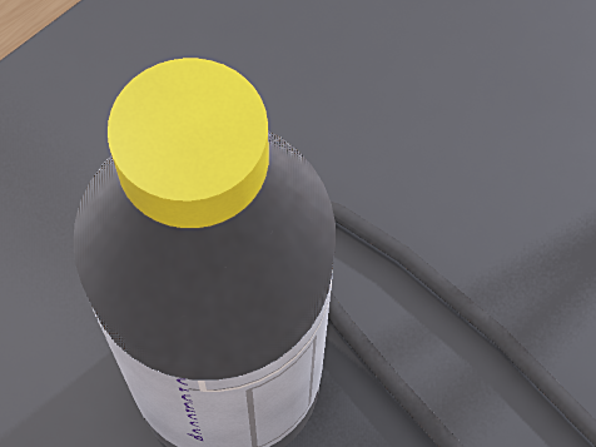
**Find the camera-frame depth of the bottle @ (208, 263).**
23.8 cm.

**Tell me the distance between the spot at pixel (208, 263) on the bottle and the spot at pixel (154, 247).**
1.1 cm.

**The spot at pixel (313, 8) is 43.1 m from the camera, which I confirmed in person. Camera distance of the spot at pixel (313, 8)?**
43.1 m can't be right. It looks like about 43.1 cm.

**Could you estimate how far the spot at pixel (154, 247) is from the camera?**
23.8 cm.

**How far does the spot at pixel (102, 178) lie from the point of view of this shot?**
25.8 cm.

